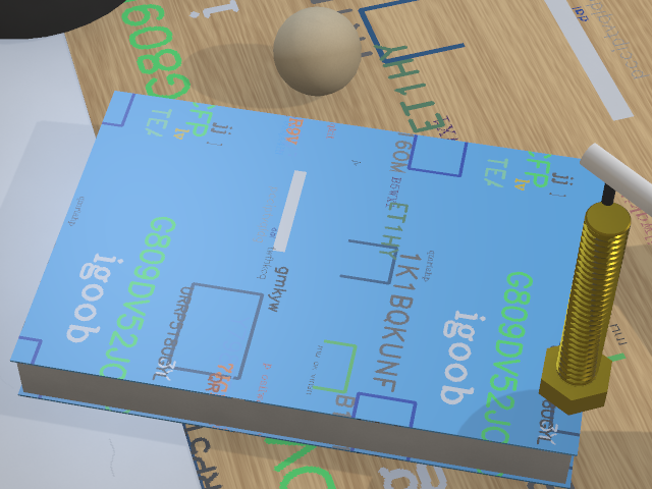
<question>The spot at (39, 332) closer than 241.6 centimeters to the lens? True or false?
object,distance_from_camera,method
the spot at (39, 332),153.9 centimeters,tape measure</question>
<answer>true</answer>
